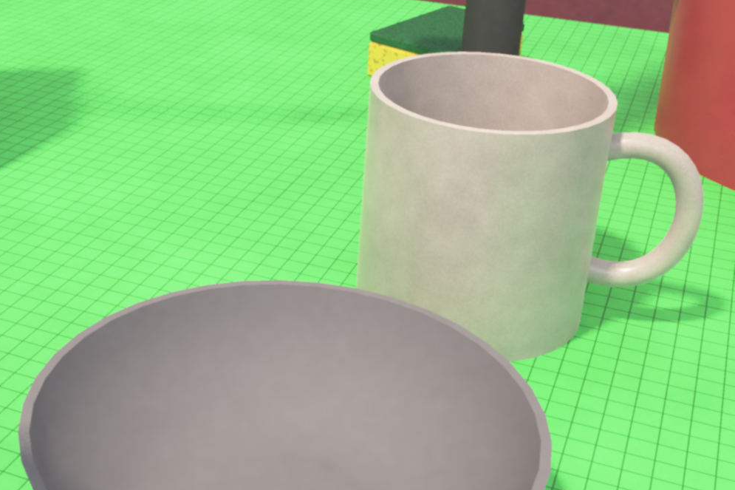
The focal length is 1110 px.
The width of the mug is 12.5 cm.
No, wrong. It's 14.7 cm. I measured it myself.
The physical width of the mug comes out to 14.7 cm.
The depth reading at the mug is 45 cm.
